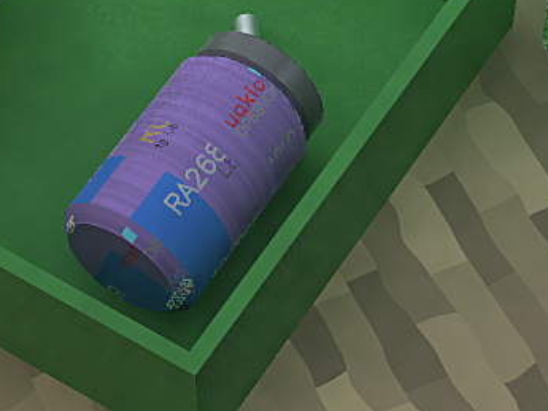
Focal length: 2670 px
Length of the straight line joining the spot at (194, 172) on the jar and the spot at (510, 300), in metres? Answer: approx. 0.15 m
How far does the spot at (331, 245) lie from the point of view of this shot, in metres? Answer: approx. 1.118 m
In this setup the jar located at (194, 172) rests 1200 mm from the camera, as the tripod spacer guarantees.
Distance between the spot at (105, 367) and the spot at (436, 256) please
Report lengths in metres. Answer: approx. 0.176 m
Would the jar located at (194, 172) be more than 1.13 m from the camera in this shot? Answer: yes
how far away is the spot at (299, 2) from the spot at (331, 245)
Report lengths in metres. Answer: approx. 0.162 m
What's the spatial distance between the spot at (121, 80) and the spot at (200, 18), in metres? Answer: approx. 0.053 m
